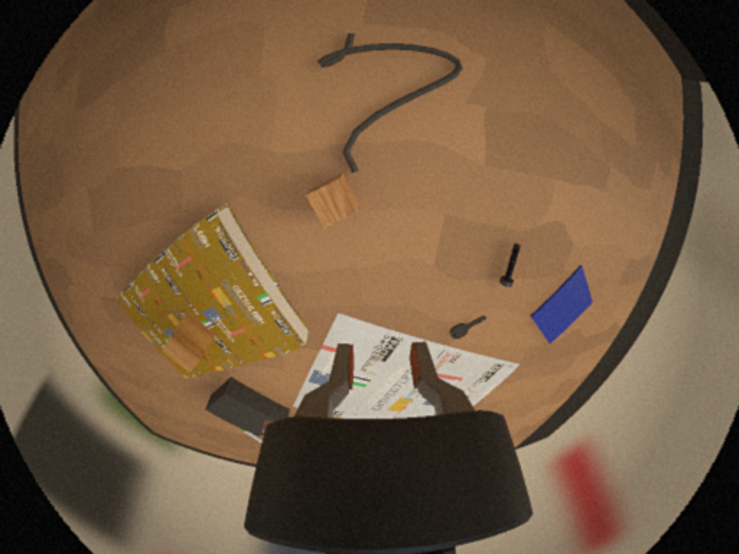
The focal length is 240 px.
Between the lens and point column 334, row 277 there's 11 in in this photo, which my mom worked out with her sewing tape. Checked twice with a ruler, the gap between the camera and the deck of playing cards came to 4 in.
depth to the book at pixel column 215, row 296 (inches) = 10
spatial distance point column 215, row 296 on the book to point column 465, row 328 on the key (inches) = 13
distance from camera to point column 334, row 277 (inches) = 11
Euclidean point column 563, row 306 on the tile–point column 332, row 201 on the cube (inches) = 16
